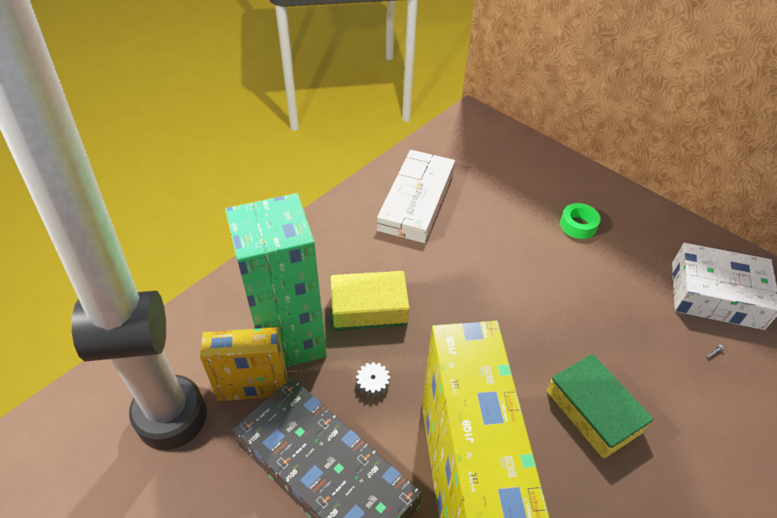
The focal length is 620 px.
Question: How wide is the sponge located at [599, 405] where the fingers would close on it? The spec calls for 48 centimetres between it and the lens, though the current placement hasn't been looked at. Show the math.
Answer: Distance from the camera ≈ 66.4 cm
Opposite edges: (574, 424), (622, 384)
Span in the image = √((622 - 574)² + (424 - 384)²) = 62 px
Real span = distance from the camera · span in the image / focal length = 66.4 · 62 / 620 = 6.6 cm
